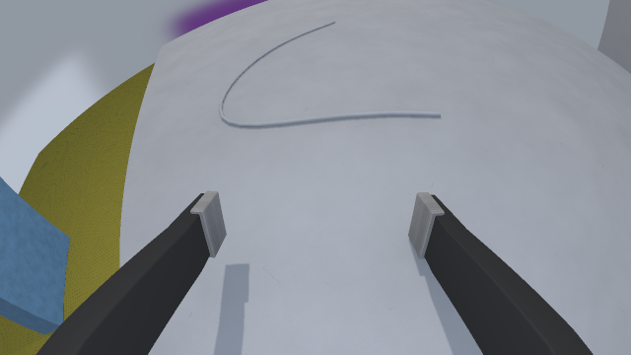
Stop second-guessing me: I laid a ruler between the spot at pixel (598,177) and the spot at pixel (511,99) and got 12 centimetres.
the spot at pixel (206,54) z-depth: 42 centimetres
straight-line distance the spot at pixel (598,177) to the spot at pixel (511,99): 12 centimetres
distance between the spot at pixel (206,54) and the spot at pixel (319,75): 30 centimetres
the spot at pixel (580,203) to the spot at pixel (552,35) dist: 50 centimetres
